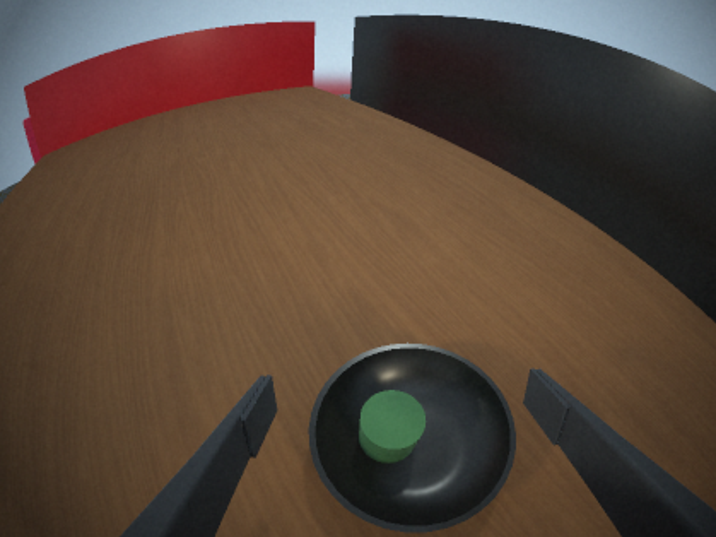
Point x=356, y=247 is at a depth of 266 mm.
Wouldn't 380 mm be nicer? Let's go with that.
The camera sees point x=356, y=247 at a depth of 266 mm.
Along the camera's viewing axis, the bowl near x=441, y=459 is 134 mm out.
